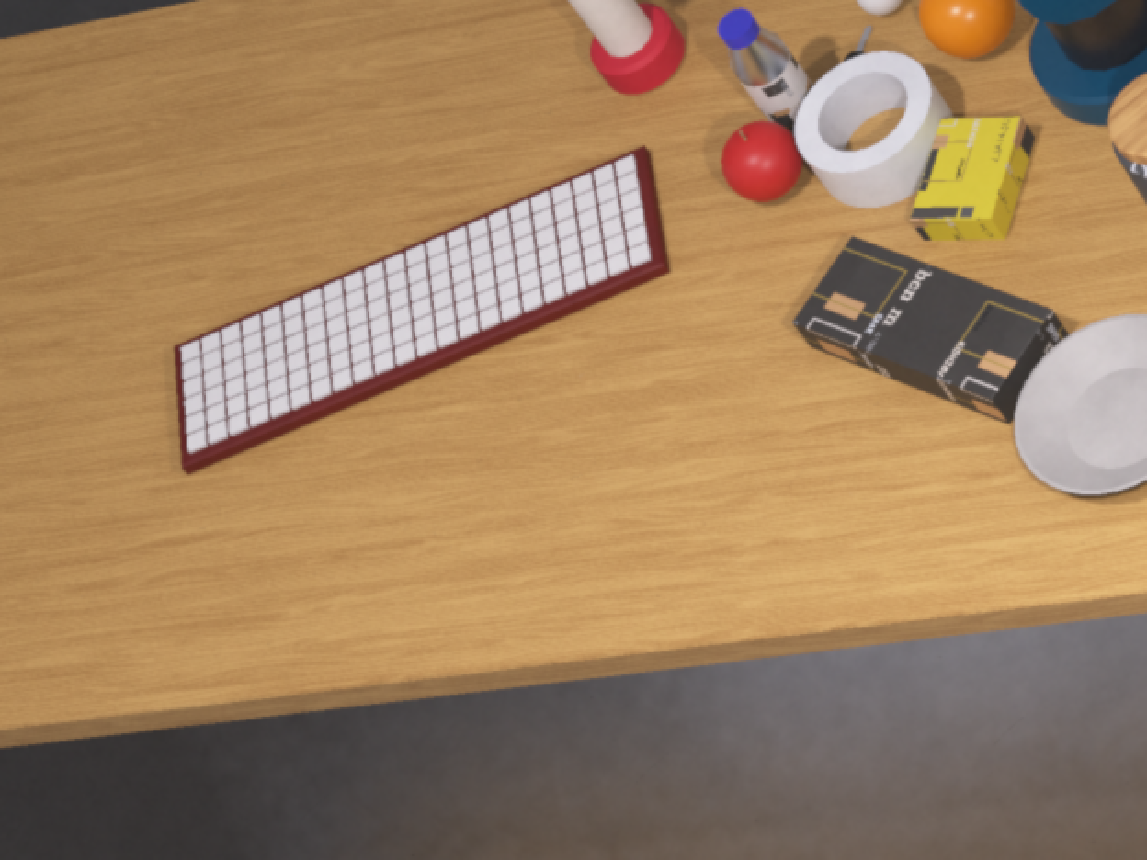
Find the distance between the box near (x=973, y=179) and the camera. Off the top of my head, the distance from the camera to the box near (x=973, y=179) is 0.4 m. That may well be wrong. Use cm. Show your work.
Real size ≈ 7.6 cm
Endpoints: (927, 165), (1019, 192)
Apparent size = √((1019 - 927)² + (192 - 165)²) = 96 px
Focal length ≈ 4420 px
Depth = focal length · real size / apparent size = 4420 · 7.6 / 96 = 349.9 cm
